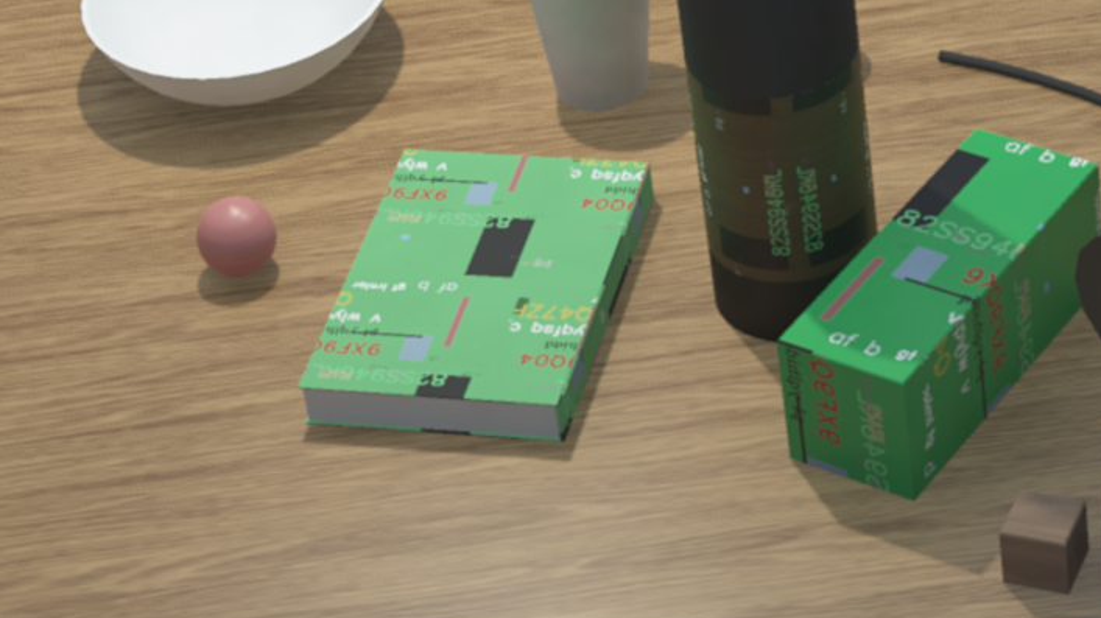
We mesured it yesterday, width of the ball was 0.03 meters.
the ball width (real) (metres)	0.03
